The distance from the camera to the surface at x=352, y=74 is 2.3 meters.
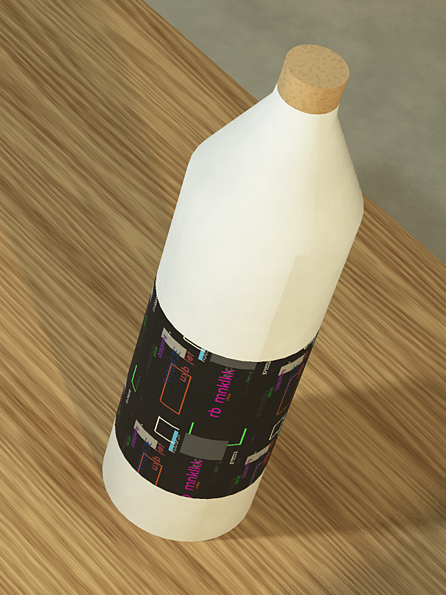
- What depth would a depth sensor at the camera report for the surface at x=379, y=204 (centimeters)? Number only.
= 215.4
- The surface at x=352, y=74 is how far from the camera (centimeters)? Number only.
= 230
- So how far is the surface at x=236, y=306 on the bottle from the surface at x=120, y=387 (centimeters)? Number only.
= 21.6
